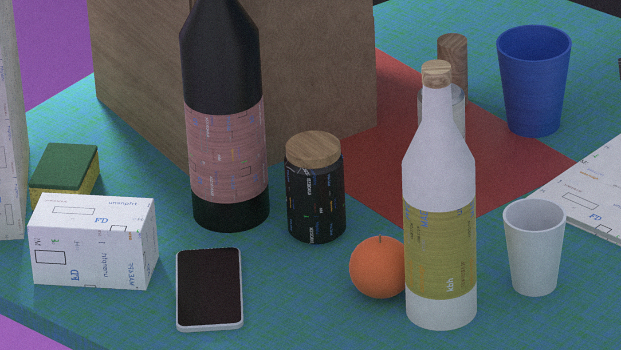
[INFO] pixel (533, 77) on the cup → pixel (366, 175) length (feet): 0.7
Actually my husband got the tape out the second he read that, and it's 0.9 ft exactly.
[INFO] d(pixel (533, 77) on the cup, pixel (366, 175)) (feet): 0.9
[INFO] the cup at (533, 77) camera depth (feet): 12.2
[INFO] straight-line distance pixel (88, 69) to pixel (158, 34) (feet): 8.5
